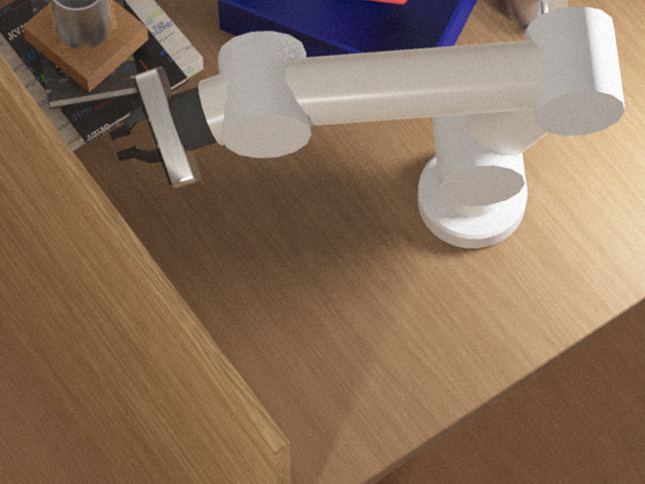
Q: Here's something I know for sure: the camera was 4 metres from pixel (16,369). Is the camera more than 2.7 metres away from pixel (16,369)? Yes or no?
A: Yes
